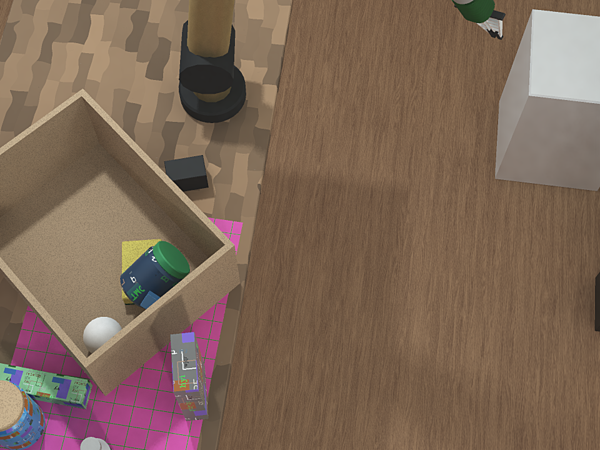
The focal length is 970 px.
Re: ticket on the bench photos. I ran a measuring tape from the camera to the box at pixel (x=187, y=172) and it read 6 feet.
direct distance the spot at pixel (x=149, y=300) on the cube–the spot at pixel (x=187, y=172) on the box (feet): 1
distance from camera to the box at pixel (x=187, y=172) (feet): 6
